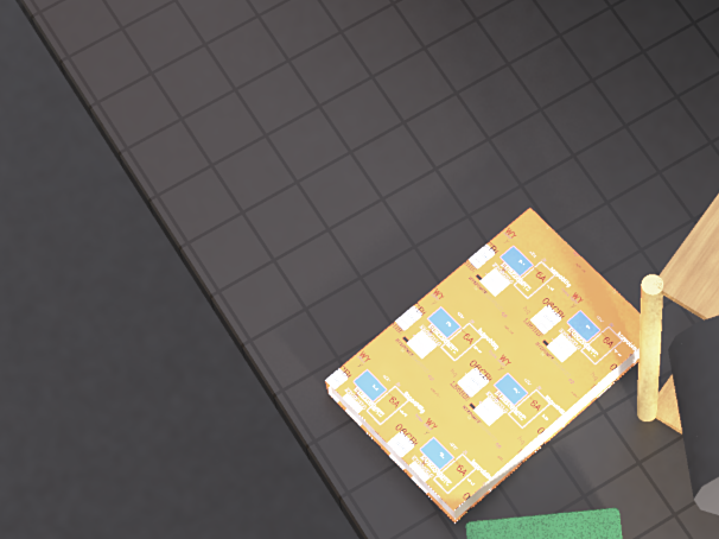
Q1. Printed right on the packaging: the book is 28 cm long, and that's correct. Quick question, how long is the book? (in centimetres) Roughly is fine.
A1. 28 cm.

